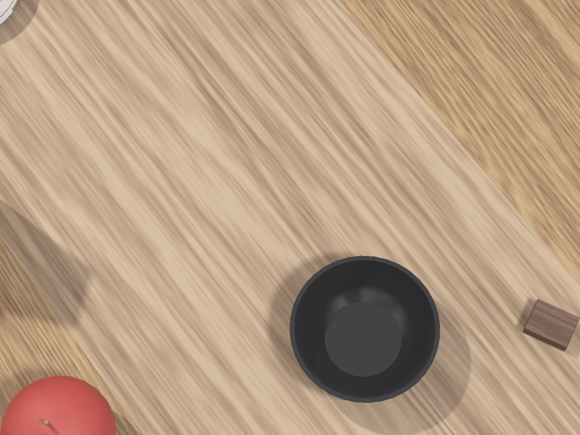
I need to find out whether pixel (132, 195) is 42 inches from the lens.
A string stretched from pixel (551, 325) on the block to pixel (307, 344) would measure 6 inches.
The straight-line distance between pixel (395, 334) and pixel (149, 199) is 8 inches.
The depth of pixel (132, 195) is 38 inches.
